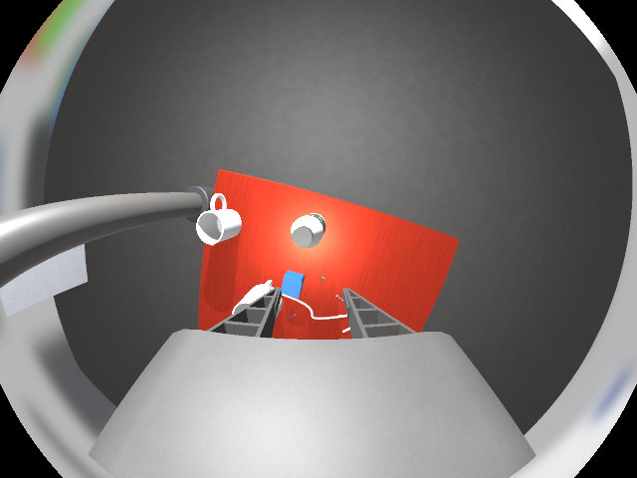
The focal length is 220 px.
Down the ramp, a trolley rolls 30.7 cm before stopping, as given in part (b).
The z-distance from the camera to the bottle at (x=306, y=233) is 31.9 cm.
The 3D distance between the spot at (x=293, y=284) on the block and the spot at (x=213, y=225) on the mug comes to 23.1 cm.
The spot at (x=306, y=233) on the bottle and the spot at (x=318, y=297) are 23.2 cm apart.
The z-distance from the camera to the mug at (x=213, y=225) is 47 cm.
